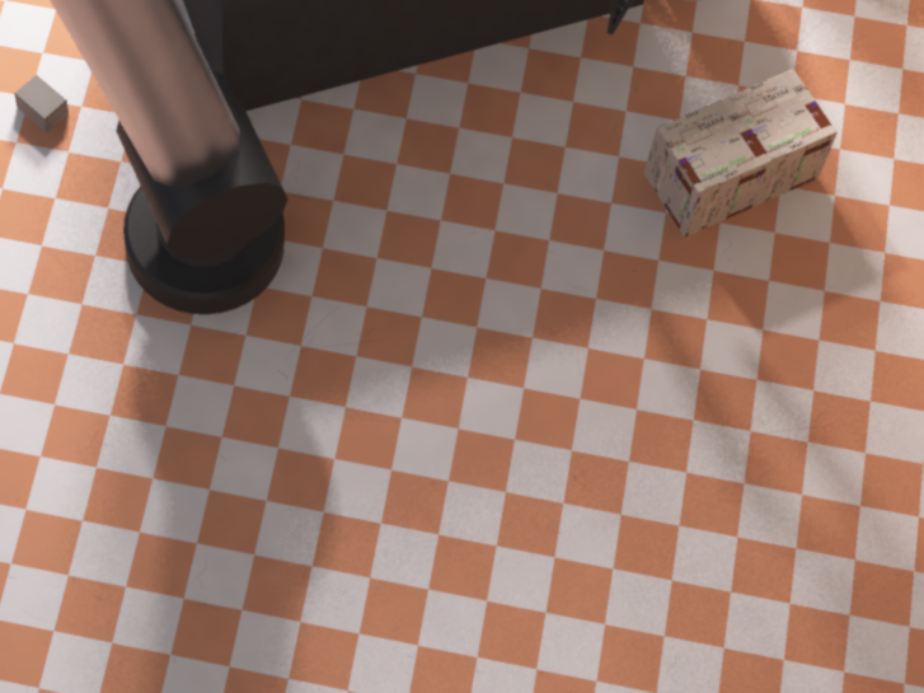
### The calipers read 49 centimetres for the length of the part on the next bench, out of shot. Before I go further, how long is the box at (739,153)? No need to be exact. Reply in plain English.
About 15 centimetres, I think.

